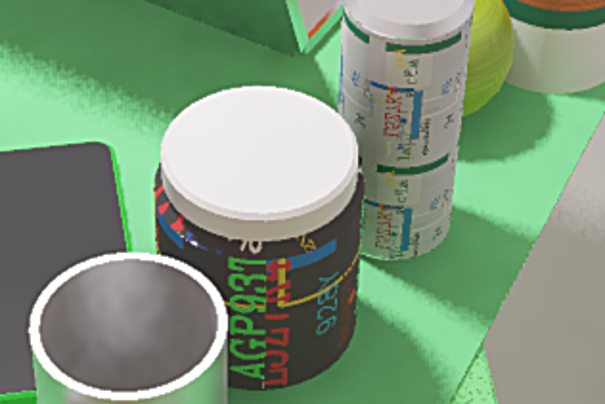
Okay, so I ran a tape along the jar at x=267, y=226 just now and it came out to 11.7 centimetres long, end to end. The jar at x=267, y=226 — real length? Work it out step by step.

Real size ~ 11.7 cm (given)
So the length is 11.7 cm.
